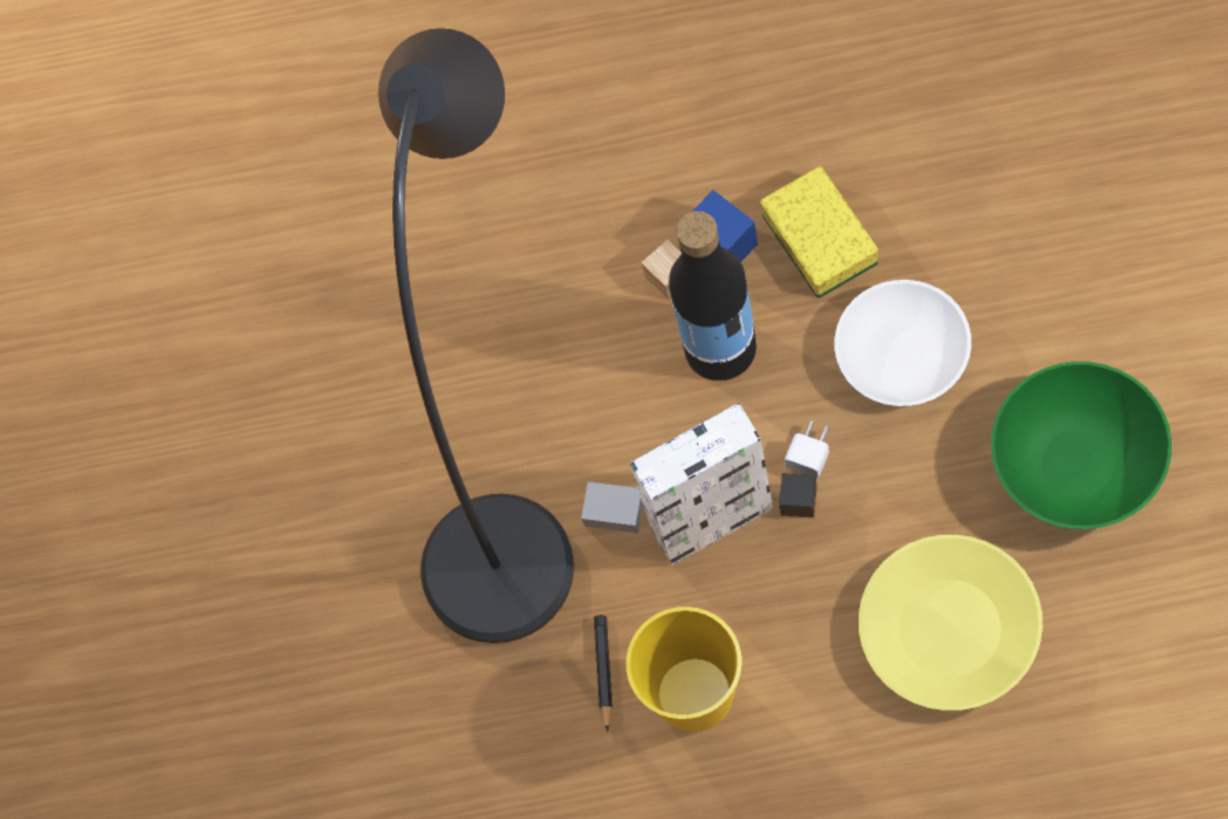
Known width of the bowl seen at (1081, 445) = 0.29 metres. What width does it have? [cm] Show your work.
Physical size = 29.0 cm, as given
No estimate is needed, so the answer is 29.0 cm.
